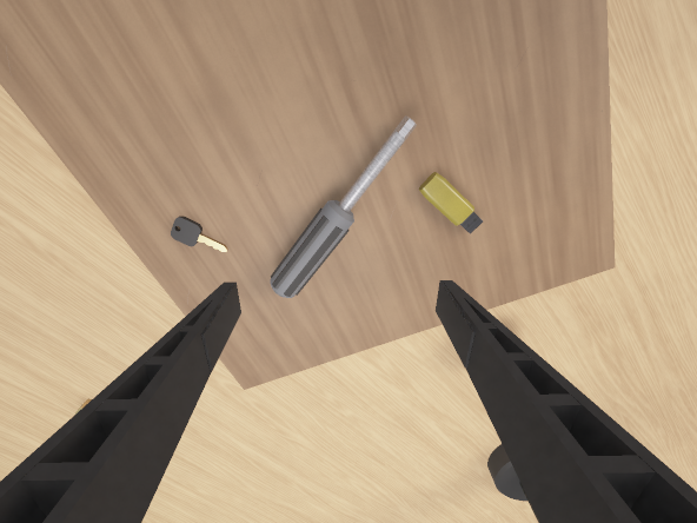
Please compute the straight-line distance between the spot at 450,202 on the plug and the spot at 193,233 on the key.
Approximately 17.8 centimetres
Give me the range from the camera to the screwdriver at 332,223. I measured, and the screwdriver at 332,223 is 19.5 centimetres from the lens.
19.5 centimetres
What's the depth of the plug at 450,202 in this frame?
Approximately 20.5 centimetres
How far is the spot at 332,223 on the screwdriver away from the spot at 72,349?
Approximately 26.1 centimetres
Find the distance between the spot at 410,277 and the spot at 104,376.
Approximately 29.1 centimetres
